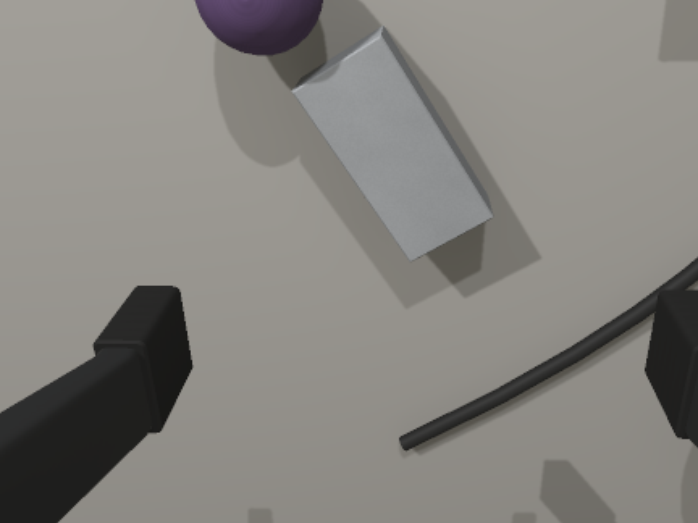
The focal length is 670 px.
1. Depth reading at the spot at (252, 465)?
33.1 centimeters
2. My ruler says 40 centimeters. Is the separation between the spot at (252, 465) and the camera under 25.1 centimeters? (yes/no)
No
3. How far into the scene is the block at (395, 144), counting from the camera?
27.4 centimeters
